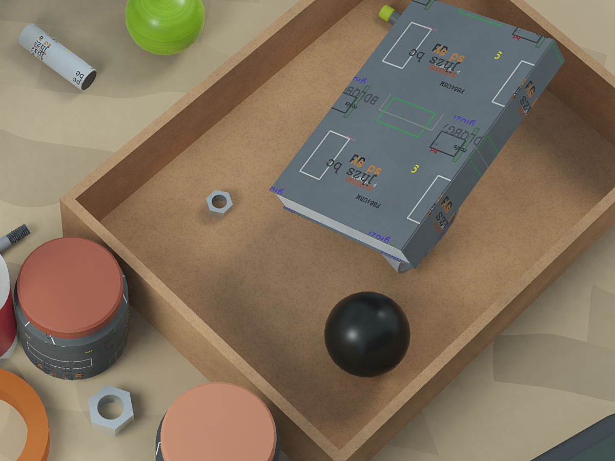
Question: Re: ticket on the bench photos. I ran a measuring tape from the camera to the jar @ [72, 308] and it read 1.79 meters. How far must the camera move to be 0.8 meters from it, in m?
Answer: That comes to 0.99 meters.

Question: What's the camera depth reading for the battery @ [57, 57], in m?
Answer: Seen from the camera, the battery @ [57, 57] lies at a depth of 2.02 meters.

